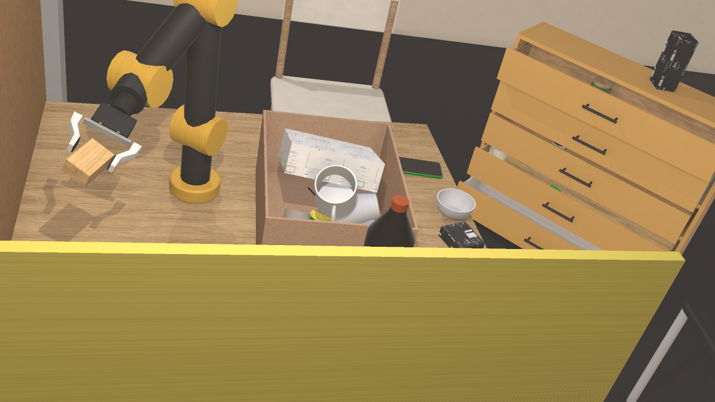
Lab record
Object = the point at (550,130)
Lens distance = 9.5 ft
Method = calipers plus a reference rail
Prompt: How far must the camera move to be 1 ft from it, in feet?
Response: 8.5

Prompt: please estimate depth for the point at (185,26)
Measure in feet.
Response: 4.8

